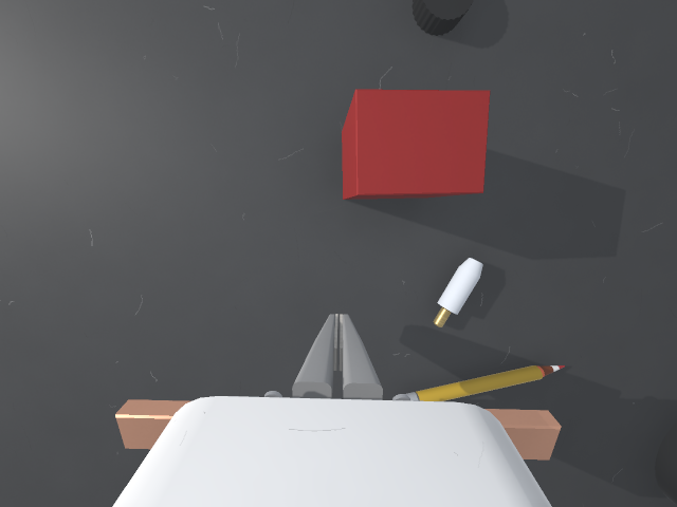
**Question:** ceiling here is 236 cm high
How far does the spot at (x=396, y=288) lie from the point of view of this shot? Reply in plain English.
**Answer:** Close to 15.3 cm.

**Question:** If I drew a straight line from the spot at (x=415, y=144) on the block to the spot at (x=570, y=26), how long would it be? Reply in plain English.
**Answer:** About 12.7 cm apart.

